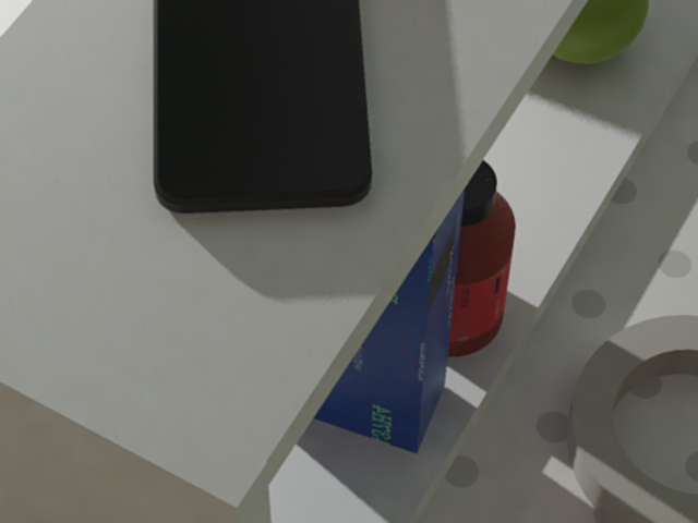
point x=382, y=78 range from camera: 65.7 cm.
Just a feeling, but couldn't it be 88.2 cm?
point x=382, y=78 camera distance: 65.7 cm.
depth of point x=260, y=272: 61.3 cm.
